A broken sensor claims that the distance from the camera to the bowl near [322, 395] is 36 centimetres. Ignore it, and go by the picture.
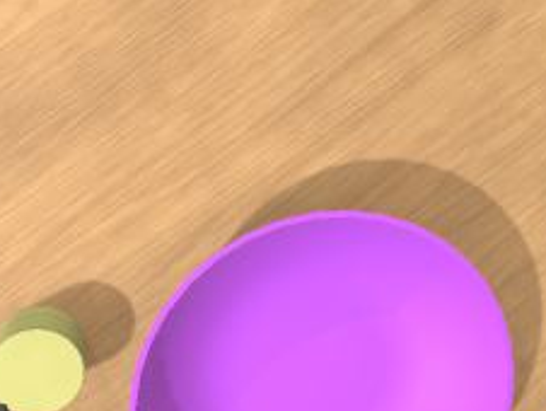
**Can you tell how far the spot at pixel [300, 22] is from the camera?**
38.8 centimetres.

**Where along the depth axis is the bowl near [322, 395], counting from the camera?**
Approximately 42.8 centimetres.

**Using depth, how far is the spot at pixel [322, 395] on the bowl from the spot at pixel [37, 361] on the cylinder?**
Around 14.5 centimetres, point to point.

